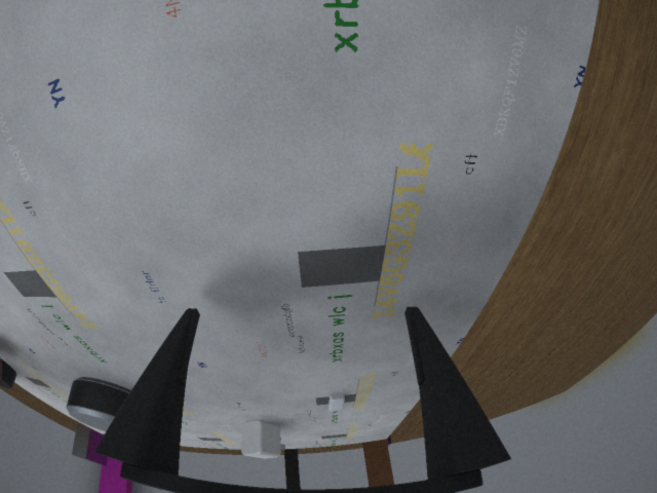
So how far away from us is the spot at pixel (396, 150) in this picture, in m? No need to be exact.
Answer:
The camera is 0.09 metres from the spot at pixel (396, 150).
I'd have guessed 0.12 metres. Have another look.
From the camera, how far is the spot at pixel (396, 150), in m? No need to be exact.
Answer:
0.09 metres, roughly.
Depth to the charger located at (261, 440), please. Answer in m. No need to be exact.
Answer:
The charger located at (261, 440) sits about 0.26 metres away.
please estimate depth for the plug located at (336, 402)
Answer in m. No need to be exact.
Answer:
Estimated at 0.23 metres.
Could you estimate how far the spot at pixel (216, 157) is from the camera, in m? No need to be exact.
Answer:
I'd estimate 0.09 metres.
